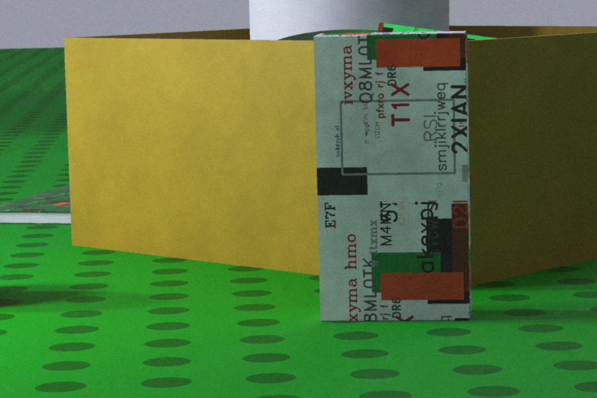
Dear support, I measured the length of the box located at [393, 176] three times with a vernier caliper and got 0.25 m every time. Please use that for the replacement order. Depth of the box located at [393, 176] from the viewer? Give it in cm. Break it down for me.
True span = 25.0 cm (as stated)
Endpoints: (390, 32), (395, 321)
Apparent span = √((395 − 390)² + (321 − 32)²) = 289 px
Focal length ≈ 1950 px
Depth = focal length × true span ÷ apparent span = 1950 × 25.0 ÷ 289 = 168.7 cm
